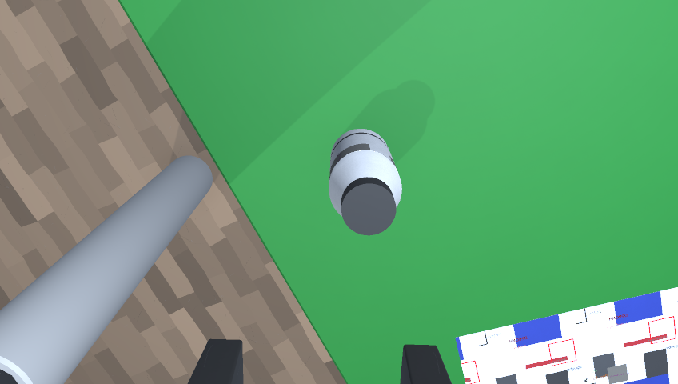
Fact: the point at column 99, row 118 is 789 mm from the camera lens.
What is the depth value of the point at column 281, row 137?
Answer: Depth: 305 mm.
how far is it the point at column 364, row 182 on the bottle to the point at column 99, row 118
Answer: It comes to 673 mm.
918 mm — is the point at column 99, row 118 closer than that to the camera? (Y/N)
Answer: Y.
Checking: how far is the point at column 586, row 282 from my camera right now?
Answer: The depth is 332 mm.
